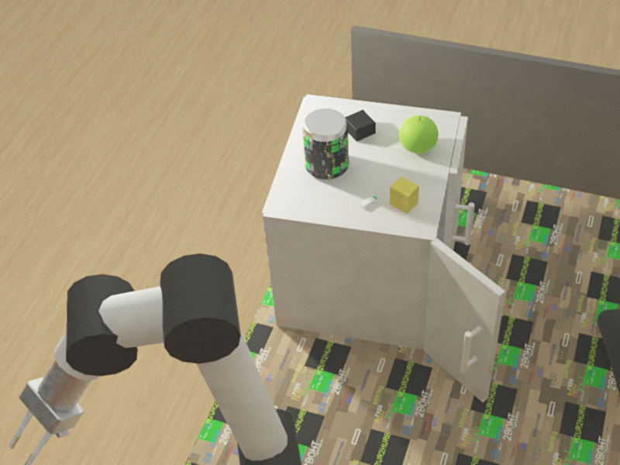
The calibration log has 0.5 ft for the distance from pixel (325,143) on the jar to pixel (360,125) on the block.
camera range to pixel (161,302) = 4.4 ft
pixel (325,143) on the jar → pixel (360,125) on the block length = 0.5 ft
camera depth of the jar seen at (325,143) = 5.9 ft
